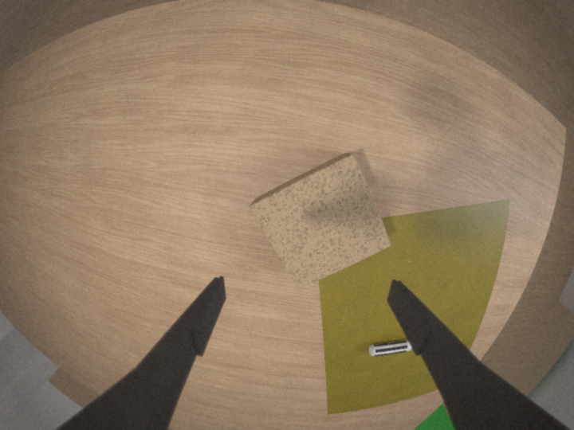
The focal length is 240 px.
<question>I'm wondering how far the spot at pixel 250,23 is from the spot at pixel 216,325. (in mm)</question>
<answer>364 mm</answer>
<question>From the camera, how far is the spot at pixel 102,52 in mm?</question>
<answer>187 mm</answer>
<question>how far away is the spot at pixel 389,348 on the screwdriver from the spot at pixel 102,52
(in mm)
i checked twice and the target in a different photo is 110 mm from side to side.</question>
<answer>557 mm</answer>
